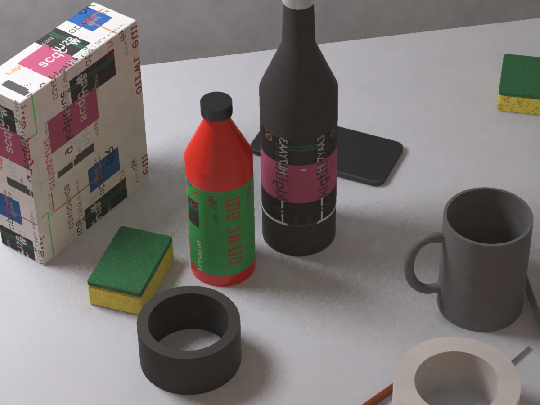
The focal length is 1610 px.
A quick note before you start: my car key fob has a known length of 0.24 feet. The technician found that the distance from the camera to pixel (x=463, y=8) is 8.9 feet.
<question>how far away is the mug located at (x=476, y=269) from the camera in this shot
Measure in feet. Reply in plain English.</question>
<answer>Along the camera's viewing axis, the mug located at (x=476, y=269) is 5.8 feet out.</answer>
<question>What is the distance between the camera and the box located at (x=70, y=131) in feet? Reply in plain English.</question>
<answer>The camera is separated from the box located at (x=70, y=131) by 6.2 feet.</answer>
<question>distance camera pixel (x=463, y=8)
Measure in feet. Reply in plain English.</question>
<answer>In camera coordinates, pixel (x=463, y=8) has a depth of 8.9 feet.</answer>
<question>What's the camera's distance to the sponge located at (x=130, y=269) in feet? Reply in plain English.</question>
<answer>The camera sees the sponge located at (x=130, y=269) at a depth of 6.2 feet.</answer>
